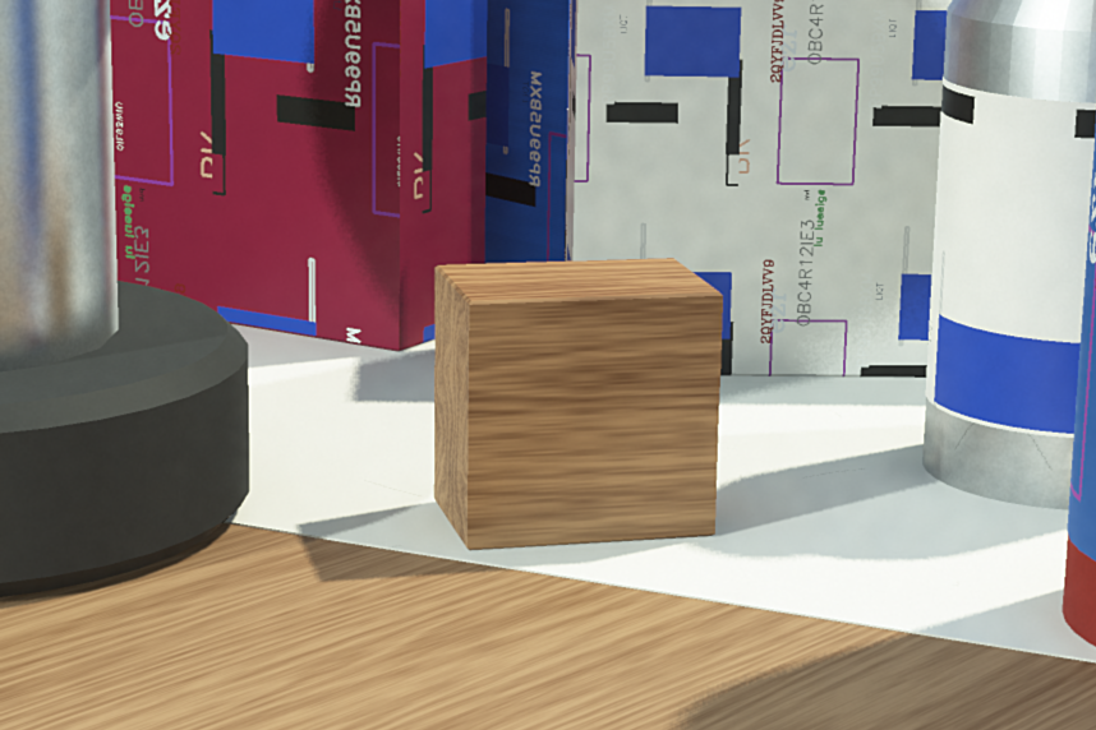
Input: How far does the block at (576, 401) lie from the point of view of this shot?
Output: About 49.6 centimeters.
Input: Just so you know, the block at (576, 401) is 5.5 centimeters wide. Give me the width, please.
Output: It's 5.5 centimeters.
